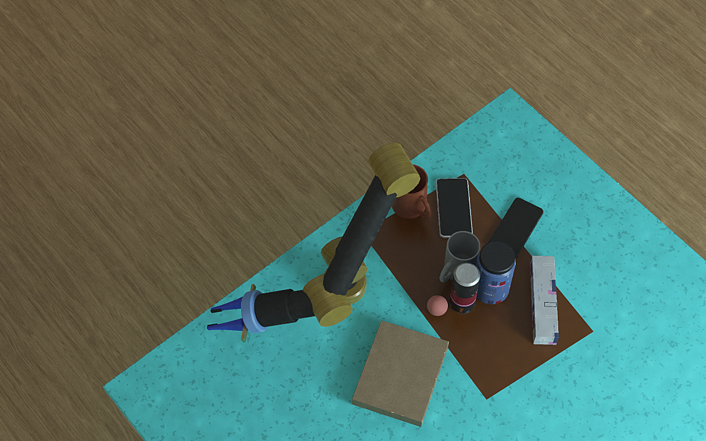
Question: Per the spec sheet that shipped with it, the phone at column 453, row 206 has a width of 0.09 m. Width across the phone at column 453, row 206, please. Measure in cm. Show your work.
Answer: Physical size ≈ 9.0 cm (given)
No estimate is needed, so the answer is 9.0 cm.
